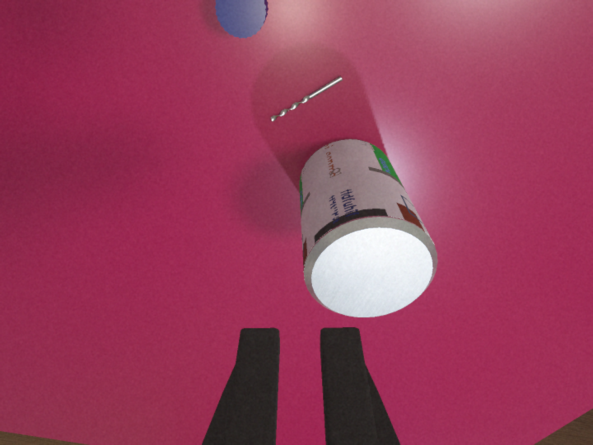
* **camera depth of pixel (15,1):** 21.6 cm
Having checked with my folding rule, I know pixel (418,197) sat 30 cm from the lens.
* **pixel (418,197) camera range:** 30 cm
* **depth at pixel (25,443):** 177.1 cm
